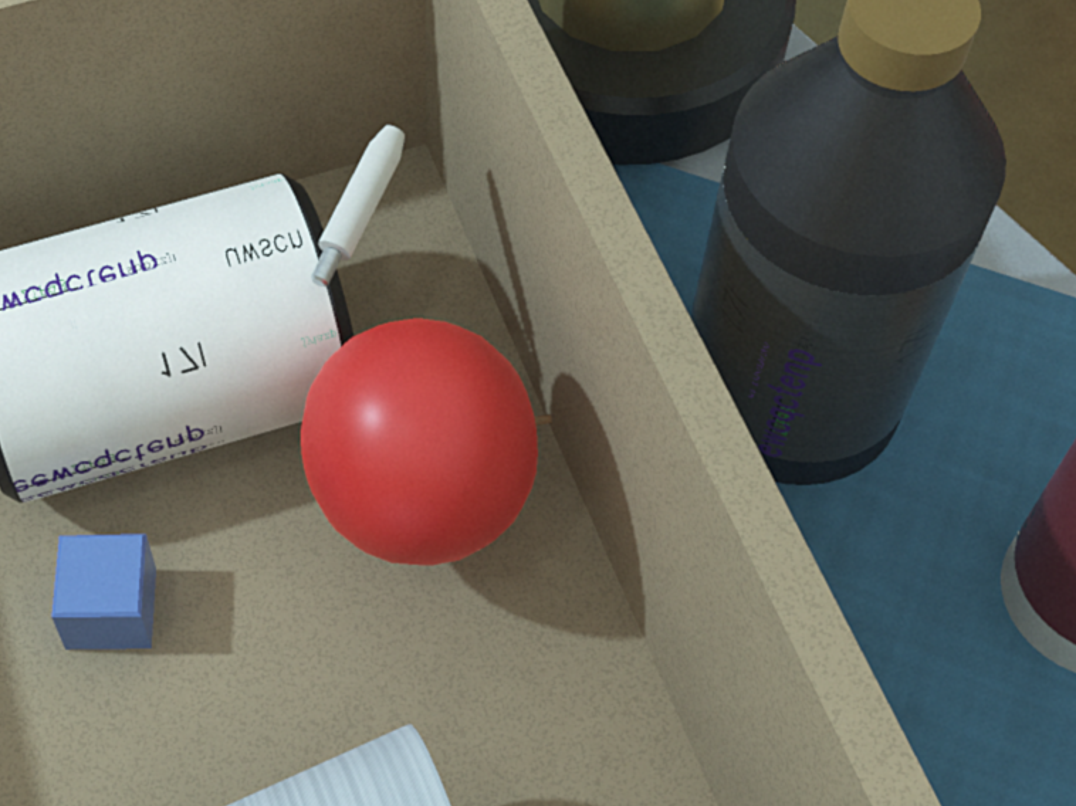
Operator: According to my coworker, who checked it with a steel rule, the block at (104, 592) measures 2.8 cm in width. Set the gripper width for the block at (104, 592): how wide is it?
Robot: 2.8 cm
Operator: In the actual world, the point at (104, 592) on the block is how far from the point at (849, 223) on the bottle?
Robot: 22.5 cm
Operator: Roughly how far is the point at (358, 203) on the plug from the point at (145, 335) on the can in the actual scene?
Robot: 7.1 cm
